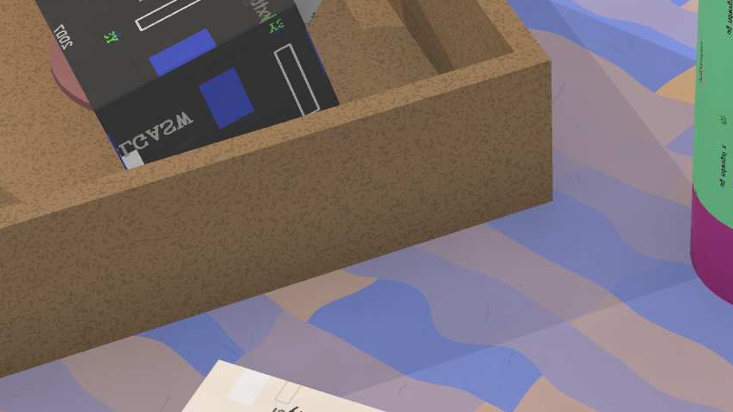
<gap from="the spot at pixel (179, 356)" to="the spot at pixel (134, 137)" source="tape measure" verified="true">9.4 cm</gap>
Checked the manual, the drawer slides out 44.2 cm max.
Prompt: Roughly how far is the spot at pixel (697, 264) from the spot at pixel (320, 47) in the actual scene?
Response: 21.7 cm

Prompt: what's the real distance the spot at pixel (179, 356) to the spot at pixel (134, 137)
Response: 9.4 cm

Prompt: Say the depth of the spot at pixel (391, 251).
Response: 110.6 cm

